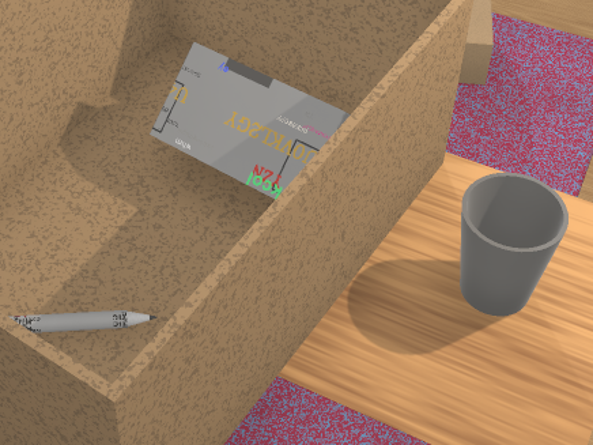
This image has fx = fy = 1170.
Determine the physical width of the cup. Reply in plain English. I'd say 5.9 cm.
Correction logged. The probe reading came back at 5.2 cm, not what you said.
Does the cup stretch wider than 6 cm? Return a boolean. False
